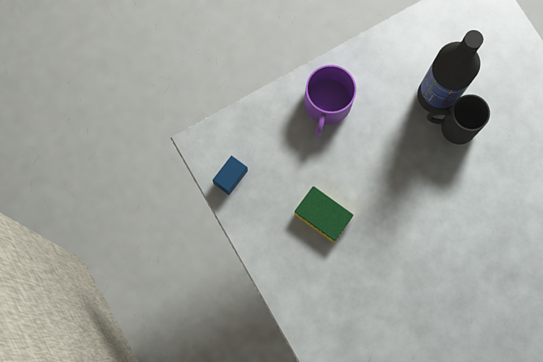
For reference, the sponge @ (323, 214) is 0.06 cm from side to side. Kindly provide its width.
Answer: That 0.06 cm doesn't fit this picture. I'd estimate 0.06 metres.
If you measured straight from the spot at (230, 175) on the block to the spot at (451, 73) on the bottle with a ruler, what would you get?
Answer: 0.43 metres
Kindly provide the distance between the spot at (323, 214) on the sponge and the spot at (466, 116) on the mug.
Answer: 0.34 metres
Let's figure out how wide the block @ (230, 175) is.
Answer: 0.04 metres
